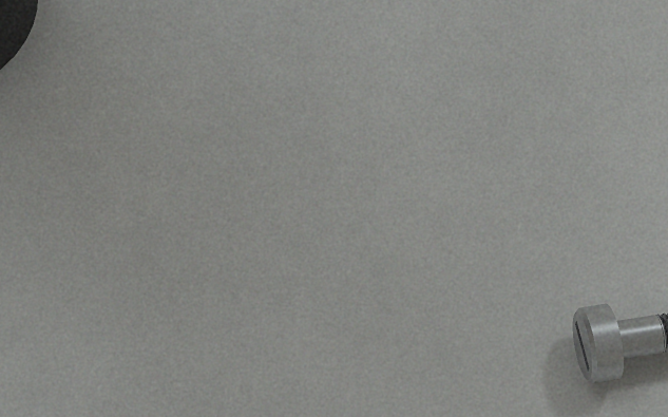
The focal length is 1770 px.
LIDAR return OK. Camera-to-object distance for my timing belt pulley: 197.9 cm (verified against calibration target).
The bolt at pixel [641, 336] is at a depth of 70.4 cm.
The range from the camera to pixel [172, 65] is 78.1 cm.
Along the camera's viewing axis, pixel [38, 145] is 76.1 cm out.
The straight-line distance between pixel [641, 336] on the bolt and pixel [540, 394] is 4.7 cm.
